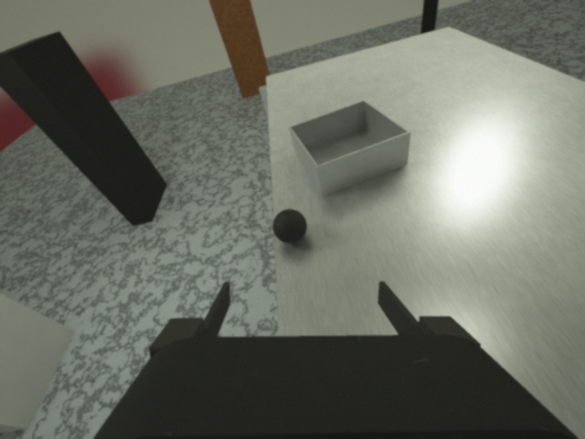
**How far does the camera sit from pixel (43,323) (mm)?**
1352 millimeters.

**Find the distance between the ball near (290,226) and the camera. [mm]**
419 millimeters.

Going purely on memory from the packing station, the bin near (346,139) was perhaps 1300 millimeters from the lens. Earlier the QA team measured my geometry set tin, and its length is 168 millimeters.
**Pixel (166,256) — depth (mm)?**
1753 millimeters.

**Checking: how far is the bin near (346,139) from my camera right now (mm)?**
635 millimeters.

